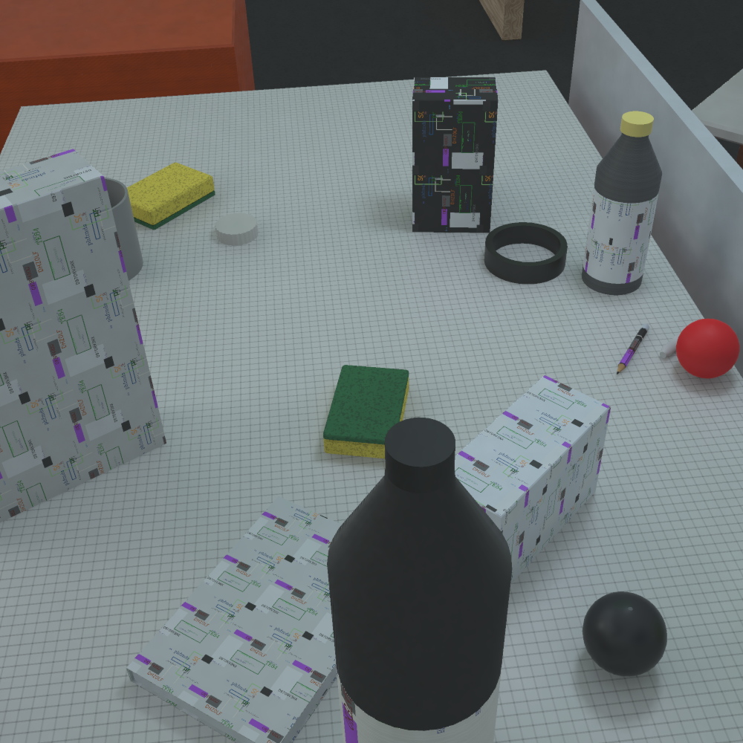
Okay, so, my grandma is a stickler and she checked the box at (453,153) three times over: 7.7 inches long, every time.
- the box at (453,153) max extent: 7.7 inches
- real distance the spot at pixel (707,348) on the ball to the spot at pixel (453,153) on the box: 15.9 inches
